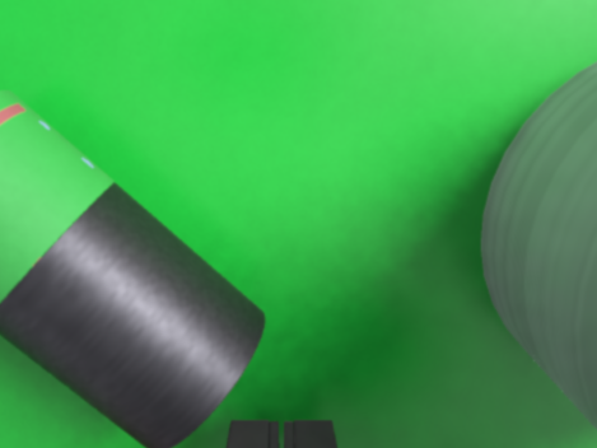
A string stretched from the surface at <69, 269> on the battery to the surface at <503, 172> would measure 8.3 cm.
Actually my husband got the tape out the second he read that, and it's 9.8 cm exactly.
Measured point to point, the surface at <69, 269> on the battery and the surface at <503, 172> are 9.8 cm apart.
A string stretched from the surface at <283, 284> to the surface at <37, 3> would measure 8.6 cm.
